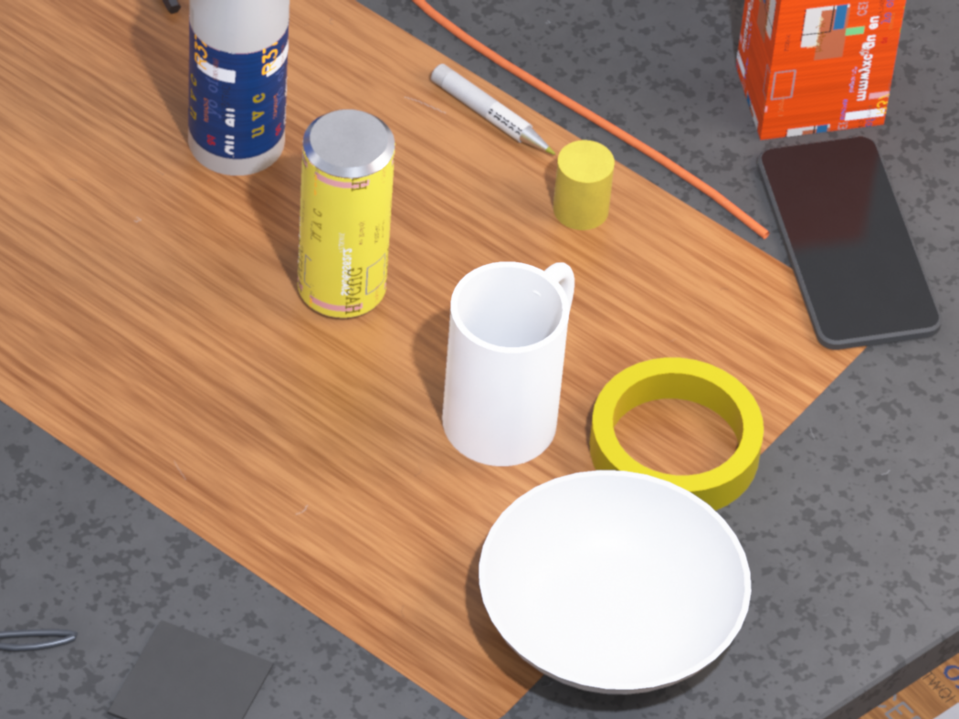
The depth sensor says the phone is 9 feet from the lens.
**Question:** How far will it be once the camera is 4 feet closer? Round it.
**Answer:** 5 feet

